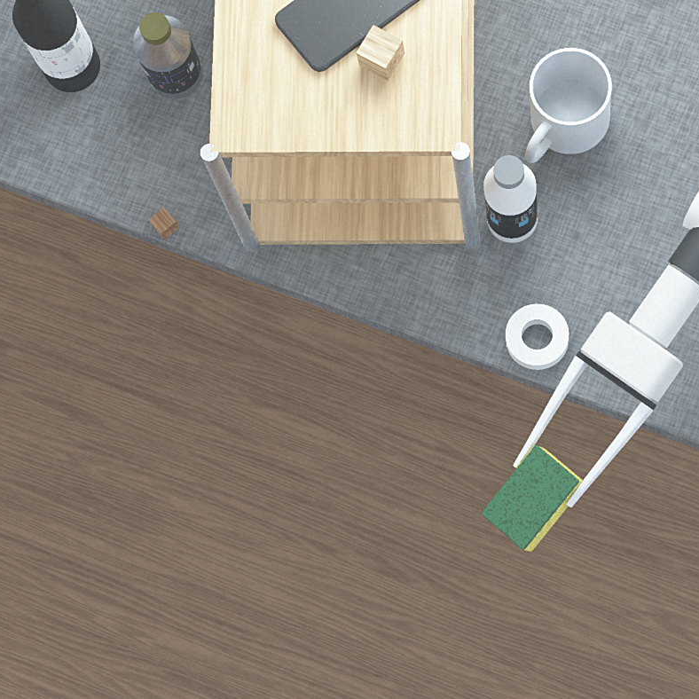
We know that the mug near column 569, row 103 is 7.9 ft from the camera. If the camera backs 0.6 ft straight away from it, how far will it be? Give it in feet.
It works out to 8.5 ft.
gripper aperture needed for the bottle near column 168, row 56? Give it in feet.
0.2 ft
